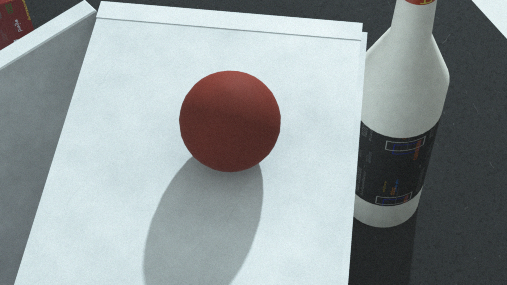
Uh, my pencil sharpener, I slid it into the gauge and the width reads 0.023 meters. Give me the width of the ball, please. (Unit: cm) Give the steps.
Distance from the camera ~ 49.0 cm
Opposite edges: (180, 128), (280, 114)
Size in the image = sqrt((280 - 180)**2 + (128 - 114)**2) = 101 px
Focal length ~ 900 px
True size = distance from the camera * size in the image / focal length = 49.0 * 101 / 900 = 5.5 cm
